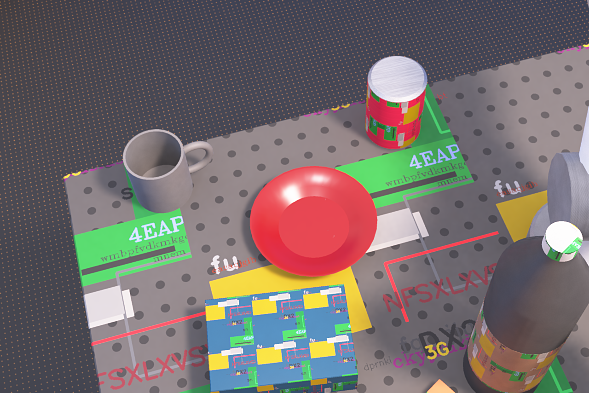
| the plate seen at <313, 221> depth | 108.9 centimeters |
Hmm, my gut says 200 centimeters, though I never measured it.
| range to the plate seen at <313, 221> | 108.9 centimeters |
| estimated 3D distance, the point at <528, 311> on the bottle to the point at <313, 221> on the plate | 38.1 centimeters |
